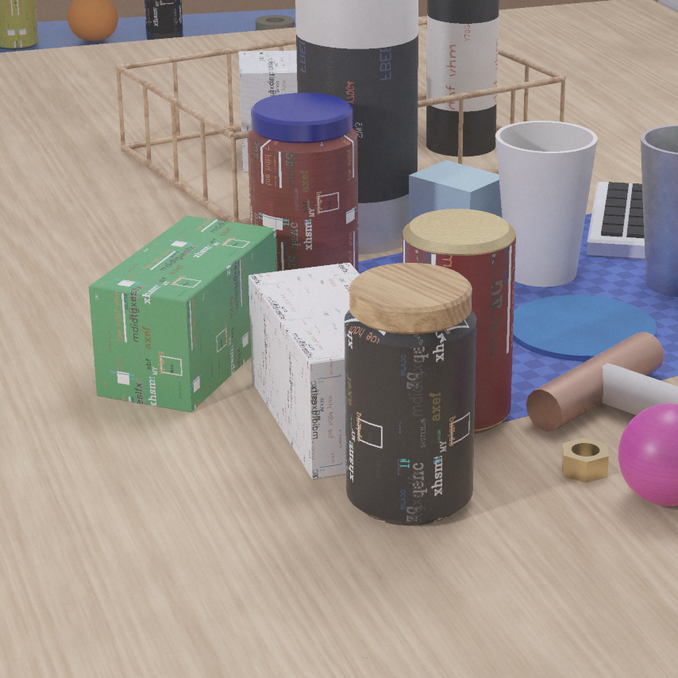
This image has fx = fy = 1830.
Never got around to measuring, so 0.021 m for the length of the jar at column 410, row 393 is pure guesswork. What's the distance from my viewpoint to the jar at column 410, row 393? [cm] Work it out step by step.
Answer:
True span ≈ 14.1 cm
Endpoints: (410, 263), (410, 525)
Apparent span = 525 − 263 = 262 px
Distance = focal length × true span / apparent span = 1830 × 14.1 / 262 = 98.5 cm
